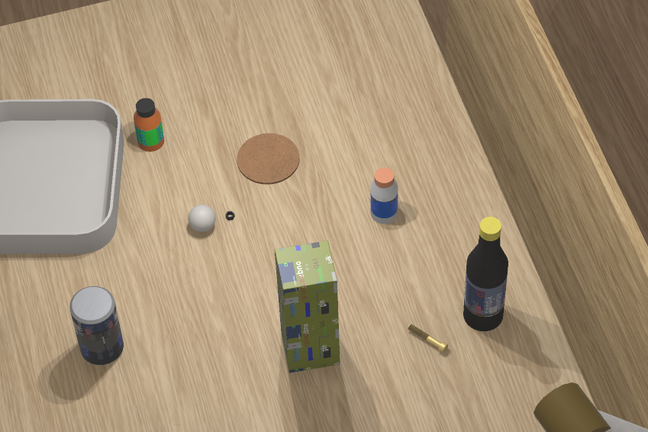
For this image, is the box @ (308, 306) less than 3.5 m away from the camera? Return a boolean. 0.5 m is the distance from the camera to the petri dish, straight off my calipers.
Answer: True.
